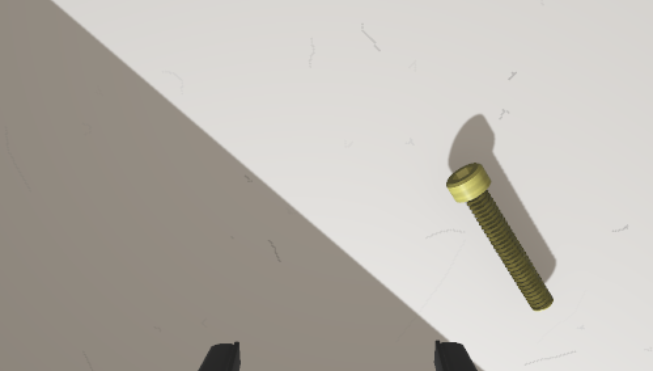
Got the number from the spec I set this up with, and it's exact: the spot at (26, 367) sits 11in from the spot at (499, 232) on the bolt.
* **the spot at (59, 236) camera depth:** 14in
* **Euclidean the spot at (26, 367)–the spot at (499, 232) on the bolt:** 11in
